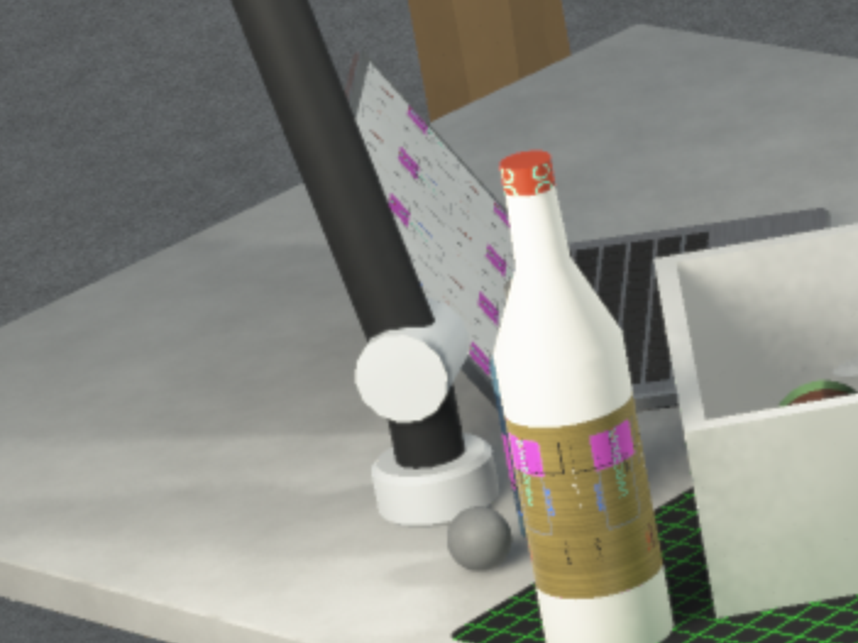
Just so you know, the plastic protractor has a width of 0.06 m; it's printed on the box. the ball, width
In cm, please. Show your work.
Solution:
Depth ≈ 389.0 cm
Edge pixels: (448, 539), (509, 539)
Size in the image = 509 - 448 = 61 px
Focal length ≈ 6400 px
Real size = depth × size in the image / focal length = 389.0 × 61 / 6400 = 3.7 cm
